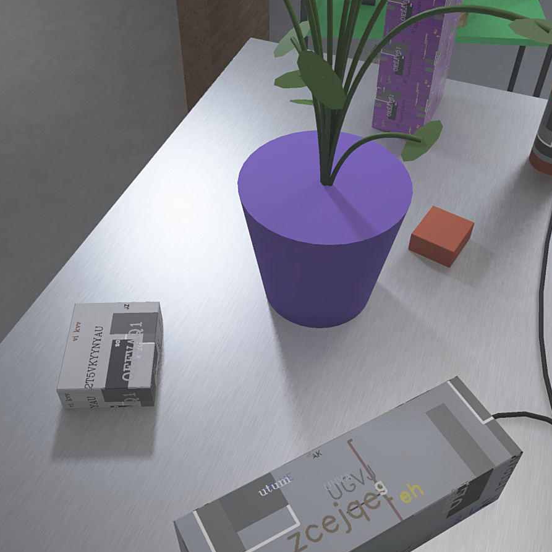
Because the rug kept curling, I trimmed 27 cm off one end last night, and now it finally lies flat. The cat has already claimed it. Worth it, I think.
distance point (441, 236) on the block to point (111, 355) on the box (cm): 32.2
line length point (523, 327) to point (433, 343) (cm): 8.5
